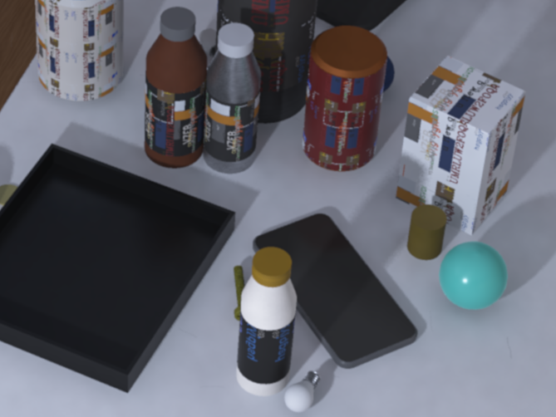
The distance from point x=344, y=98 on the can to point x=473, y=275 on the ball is 19 centimetres.
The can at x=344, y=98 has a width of 6 centimetres.
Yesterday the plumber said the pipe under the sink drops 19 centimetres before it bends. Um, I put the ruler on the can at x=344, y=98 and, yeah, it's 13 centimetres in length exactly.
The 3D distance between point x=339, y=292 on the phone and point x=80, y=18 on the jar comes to 33 centimetres.
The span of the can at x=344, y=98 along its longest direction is 13 centimetres.
